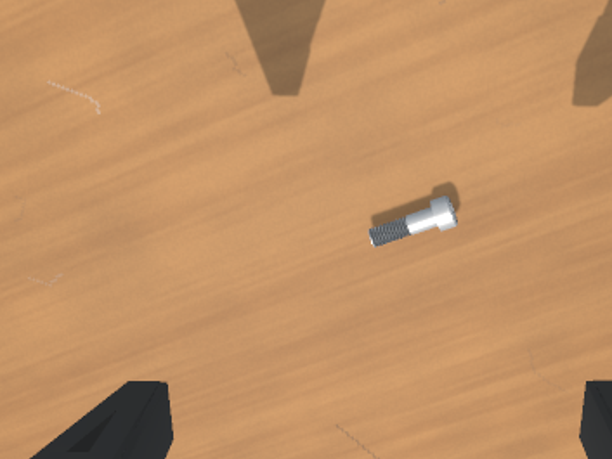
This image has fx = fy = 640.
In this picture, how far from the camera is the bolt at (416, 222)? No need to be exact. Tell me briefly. 15 centimetres.
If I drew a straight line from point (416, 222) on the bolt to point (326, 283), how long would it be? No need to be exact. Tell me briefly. Just about 3 centimetres.
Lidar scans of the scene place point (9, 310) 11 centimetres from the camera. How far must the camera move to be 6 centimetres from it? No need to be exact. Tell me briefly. That comes to 5 centimetres.
